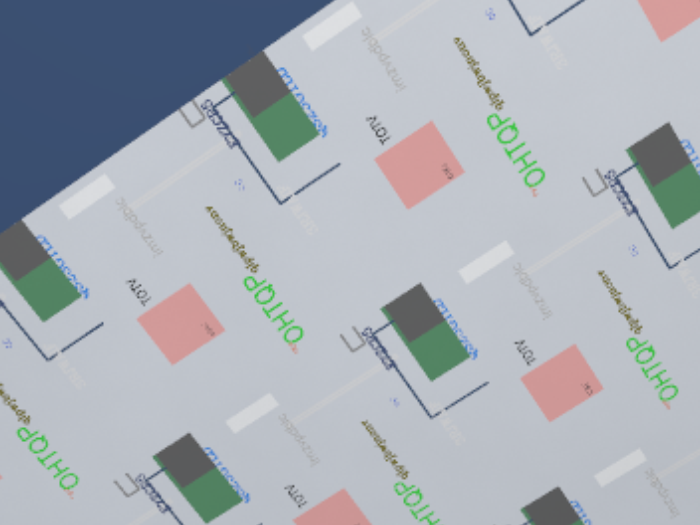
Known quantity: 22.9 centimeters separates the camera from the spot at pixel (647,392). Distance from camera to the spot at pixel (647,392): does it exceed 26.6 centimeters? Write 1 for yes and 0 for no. 0
